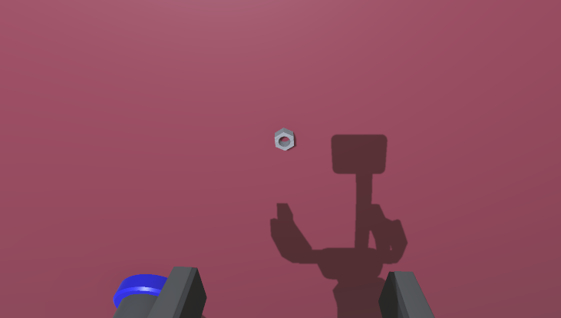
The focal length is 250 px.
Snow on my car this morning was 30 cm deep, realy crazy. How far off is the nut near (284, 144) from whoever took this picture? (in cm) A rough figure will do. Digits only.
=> 22
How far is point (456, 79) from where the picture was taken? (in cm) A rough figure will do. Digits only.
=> 19
